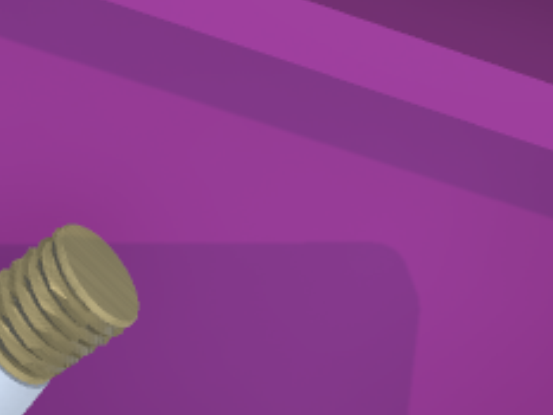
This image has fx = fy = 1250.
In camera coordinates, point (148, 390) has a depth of 198 millimetres.
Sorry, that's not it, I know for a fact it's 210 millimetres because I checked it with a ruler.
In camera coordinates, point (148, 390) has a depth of 210 millimetres.
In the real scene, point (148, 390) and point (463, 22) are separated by 90 millimetres, point to point.
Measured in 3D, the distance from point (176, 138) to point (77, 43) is 21 millimetres.
